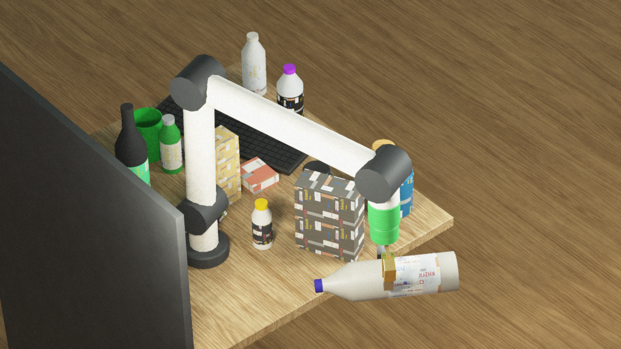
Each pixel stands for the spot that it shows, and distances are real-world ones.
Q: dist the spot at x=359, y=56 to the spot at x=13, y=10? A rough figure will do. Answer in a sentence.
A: A straight line from the spot at x=359, y=56 to the spot at x=13, y=10 would be 4 feet long.
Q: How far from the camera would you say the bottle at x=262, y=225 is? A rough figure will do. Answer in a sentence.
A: The bottle at x=262, y=225 sits 14 feet from the camera.
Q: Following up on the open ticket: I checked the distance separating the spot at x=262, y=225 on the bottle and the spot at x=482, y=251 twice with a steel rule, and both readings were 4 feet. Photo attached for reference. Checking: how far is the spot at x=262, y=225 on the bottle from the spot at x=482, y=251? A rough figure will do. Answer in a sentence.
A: The straight-line distance between the spot at x=262, y=225 on the bottle and the spot at x=482, y=251 is 4 feet.
